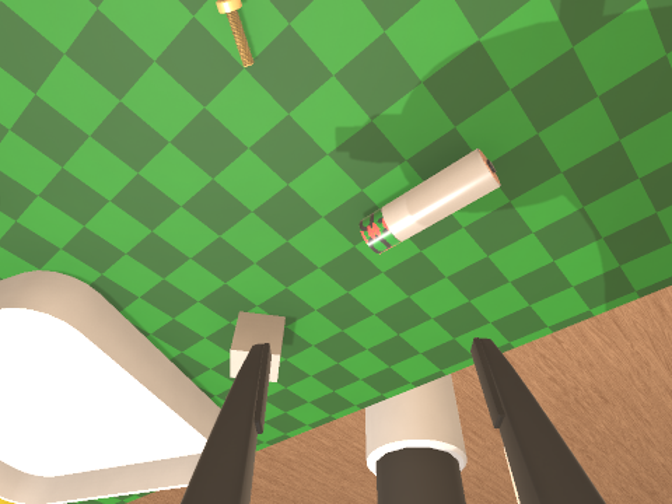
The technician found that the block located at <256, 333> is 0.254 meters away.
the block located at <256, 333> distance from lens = 0.254 meters.
